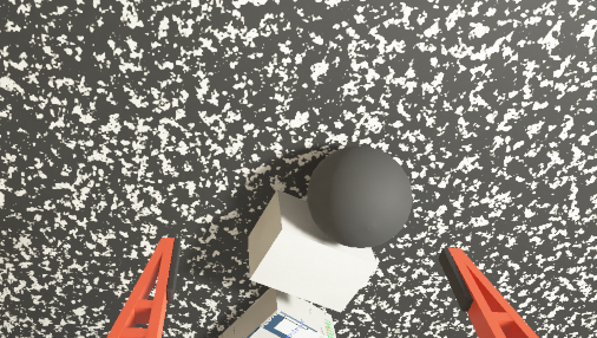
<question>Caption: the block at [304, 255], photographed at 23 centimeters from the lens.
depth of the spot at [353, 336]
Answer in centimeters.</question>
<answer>30.8 cm</answer>
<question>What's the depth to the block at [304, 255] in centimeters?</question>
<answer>23 cm</answer>
